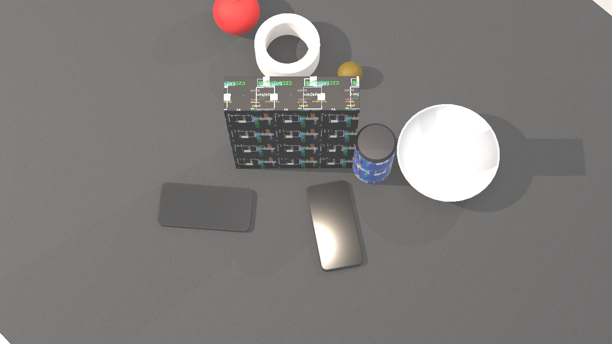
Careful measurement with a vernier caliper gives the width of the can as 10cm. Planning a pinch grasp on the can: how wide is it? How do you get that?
Physical size = 10.0 cm (given)
There's nothing to calculate: the width is 10.0 cm.
